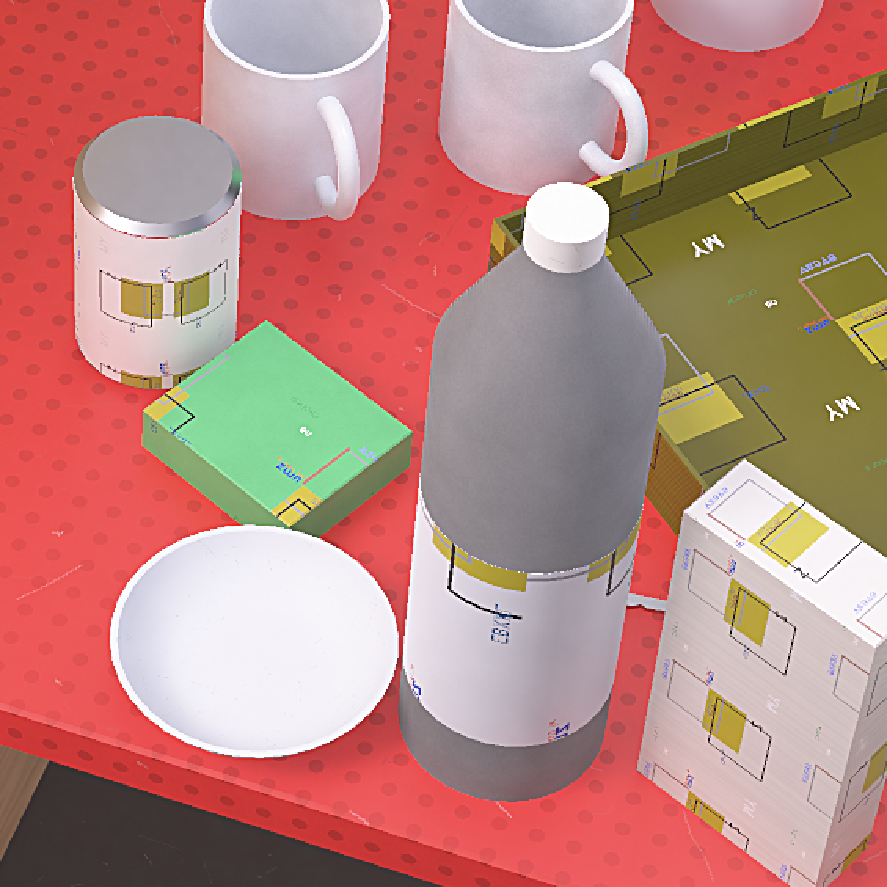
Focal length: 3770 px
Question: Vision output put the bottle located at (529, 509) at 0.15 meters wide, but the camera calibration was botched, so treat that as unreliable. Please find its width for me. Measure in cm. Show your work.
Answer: Depth ≈ 145.0 cm
Edges: (421, 473), (641, 510)
Span in pixels = √((641 - 421)² + (510 - 473)²) = 223 px
Real span = depth · span in pixels / focal length = 145.0 · 223 / 3770 = 8.6 cm
